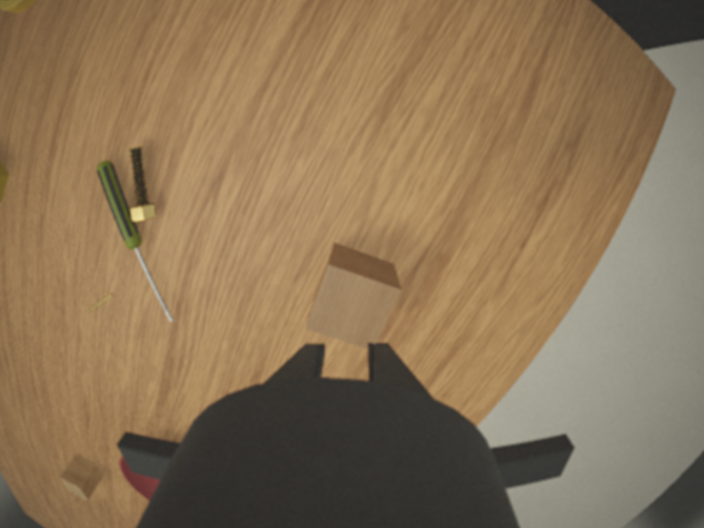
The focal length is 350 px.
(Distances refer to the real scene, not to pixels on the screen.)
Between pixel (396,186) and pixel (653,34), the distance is 35 cm.
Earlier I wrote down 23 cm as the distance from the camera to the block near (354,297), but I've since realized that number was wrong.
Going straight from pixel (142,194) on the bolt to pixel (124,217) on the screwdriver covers 3 cm.
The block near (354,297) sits 21 cm from the camera.
